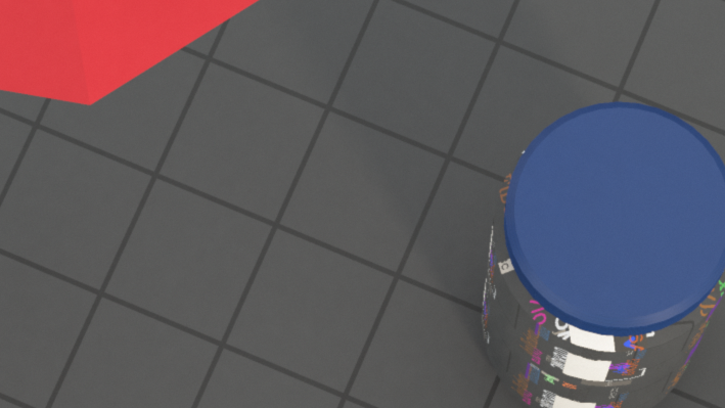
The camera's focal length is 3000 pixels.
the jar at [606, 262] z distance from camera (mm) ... 708
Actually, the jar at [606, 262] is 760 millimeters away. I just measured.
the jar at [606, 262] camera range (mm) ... 760
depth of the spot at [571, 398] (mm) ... 851
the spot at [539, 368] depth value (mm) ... 831
